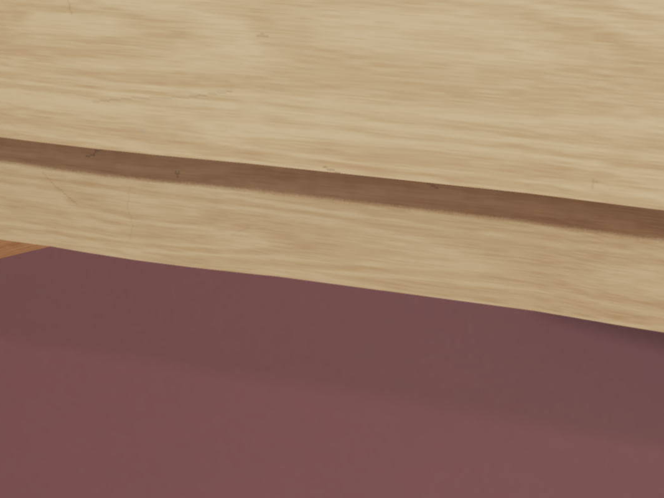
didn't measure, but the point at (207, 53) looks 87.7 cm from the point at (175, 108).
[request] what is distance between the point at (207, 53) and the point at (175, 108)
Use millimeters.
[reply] 14 millimeters
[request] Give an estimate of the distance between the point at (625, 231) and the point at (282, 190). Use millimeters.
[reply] 80 millimeters
